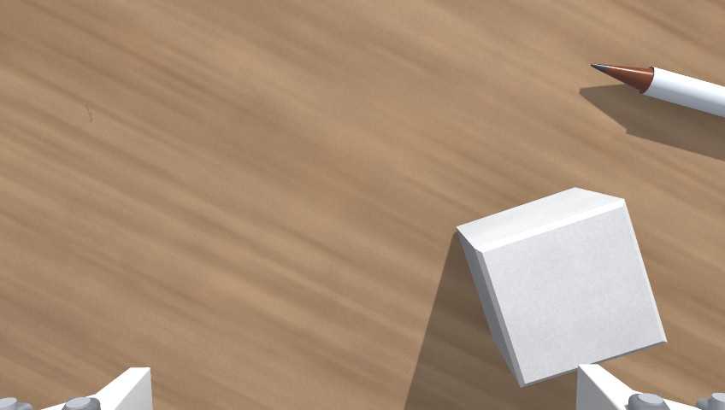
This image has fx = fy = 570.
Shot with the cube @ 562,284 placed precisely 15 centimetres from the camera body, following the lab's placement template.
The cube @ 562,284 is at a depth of 15 centimetres.
